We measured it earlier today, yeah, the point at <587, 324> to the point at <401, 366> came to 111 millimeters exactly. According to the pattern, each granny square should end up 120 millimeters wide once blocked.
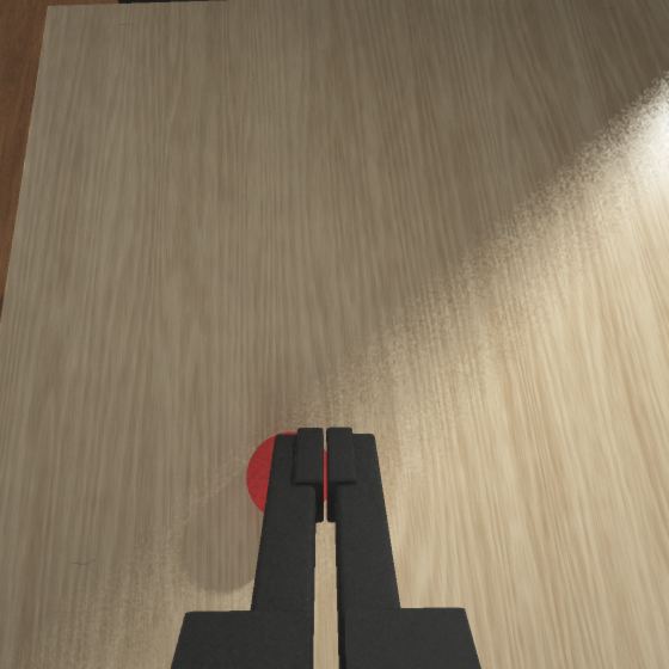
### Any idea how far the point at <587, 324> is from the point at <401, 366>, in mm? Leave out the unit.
111

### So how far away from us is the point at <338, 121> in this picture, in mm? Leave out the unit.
333

